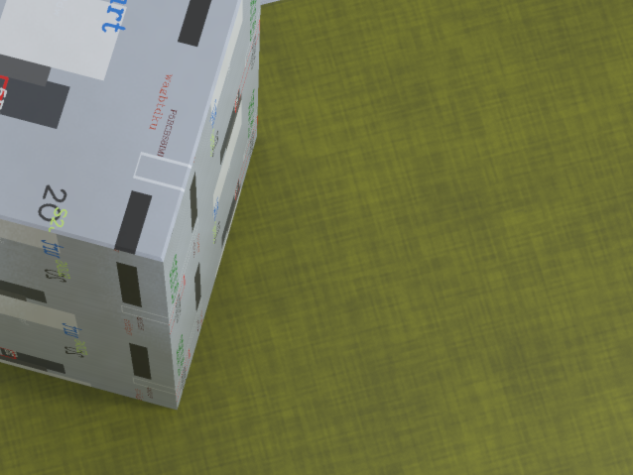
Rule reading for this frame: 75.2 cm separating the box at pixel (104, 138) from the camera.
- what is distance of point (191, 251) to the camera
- 82.3 cm
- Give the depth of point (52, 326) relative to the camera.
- 85.6 cm
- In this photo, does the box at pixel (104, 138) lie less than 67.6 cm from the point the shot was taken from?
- no
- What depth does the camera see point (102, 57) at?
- 76 cm
